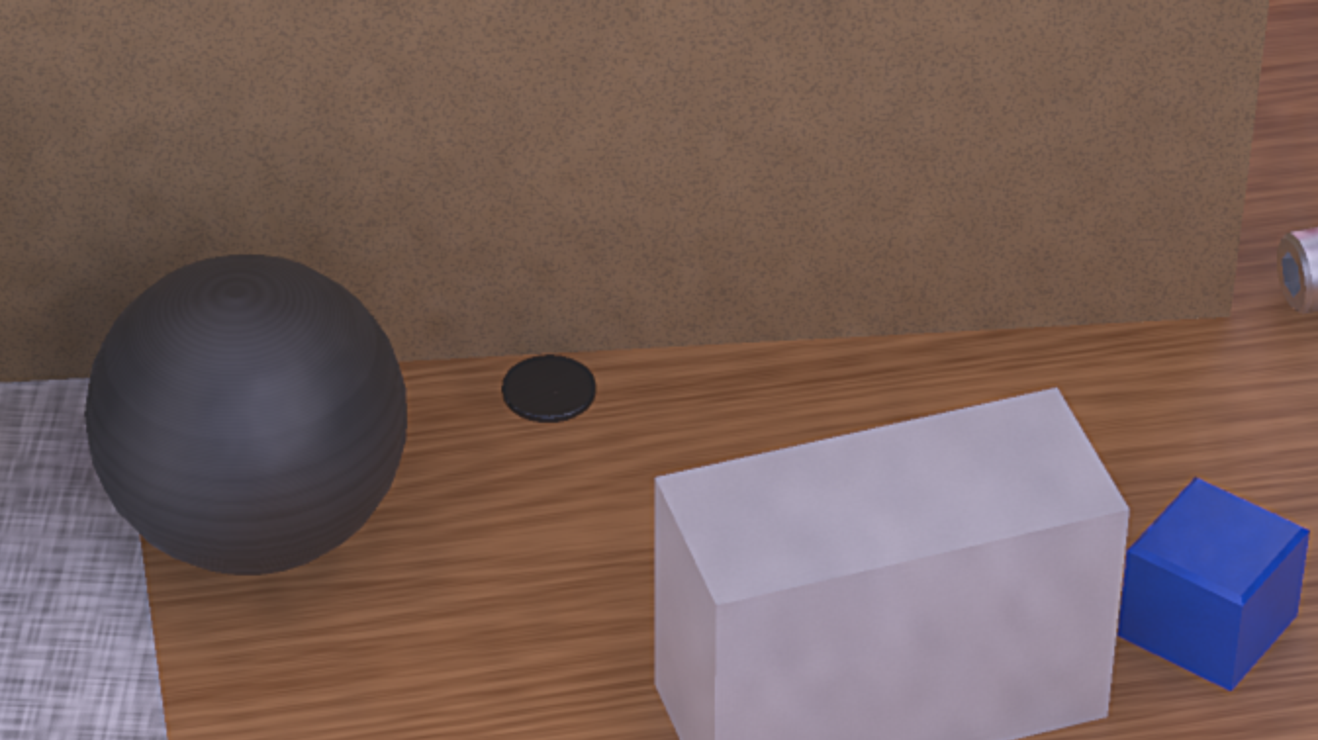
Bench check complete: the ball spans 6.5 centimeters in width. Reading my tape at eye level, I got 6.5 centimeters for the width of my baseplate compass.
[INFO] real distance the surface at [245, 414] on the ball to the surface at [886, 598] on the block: 13.4 centimeters.
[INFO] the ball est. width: 6.5 centimeters.
